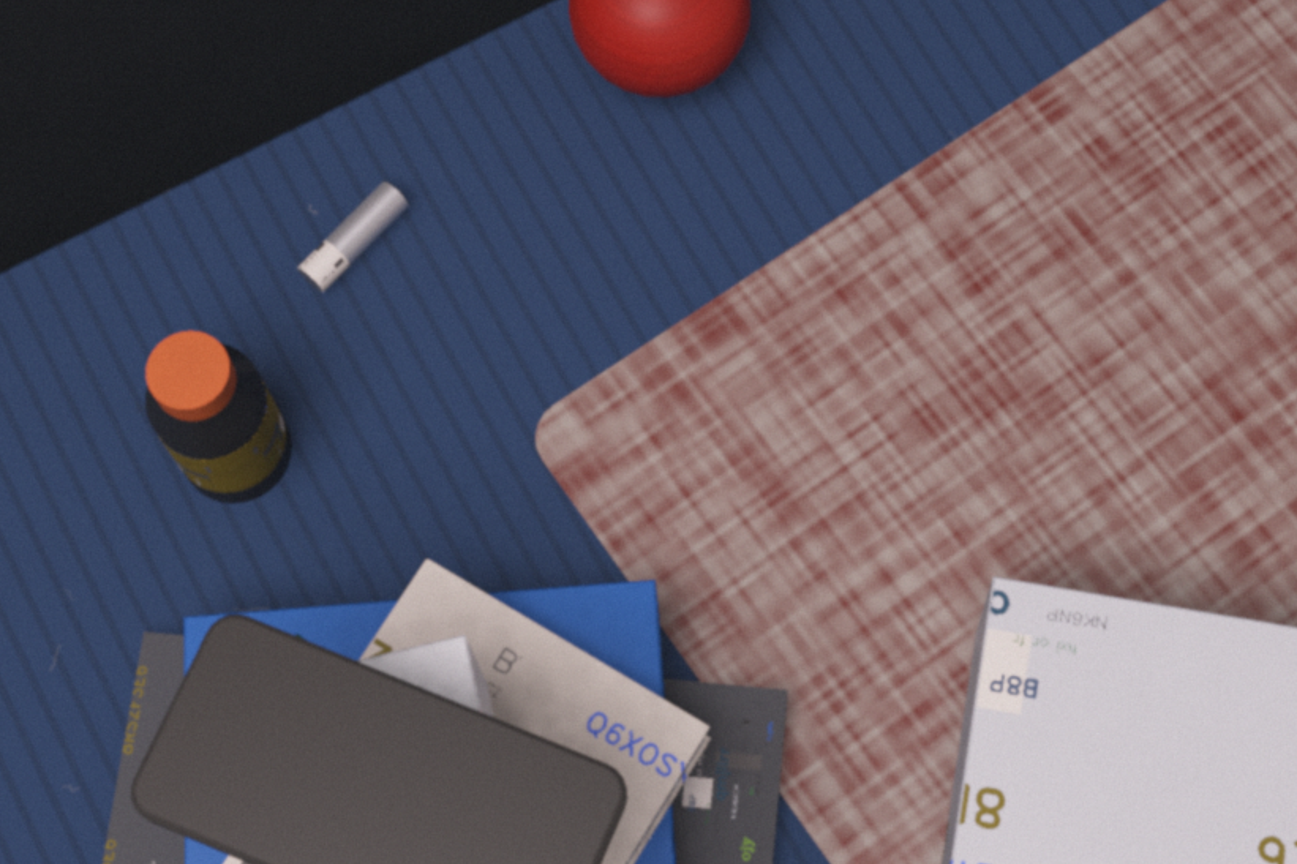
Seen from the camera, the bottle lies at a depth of 0.957 m.
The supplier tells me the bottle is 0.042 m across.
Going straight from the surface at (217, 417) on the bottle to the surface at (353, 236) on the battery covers 0.124 m.
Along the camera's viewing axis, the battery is 1.06 m out.
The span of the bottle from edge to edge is 0.042 m.
